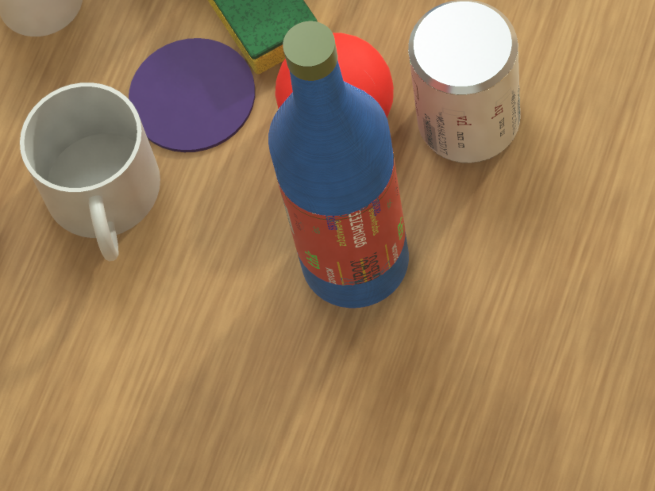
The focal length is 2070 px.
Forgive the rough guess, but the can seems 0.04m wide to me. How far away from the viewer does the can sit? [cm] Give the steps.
Actual span ≈ 7.2 cm
Endpoints: (412, 83), (519, 79)
Span in the image = sqrt((519 - 412)^2 + (83 - 79)^2) = 107 px
Depth = focal length * actual span / span in the image = 2070 * 7.2 / 107 = 139.3 cm
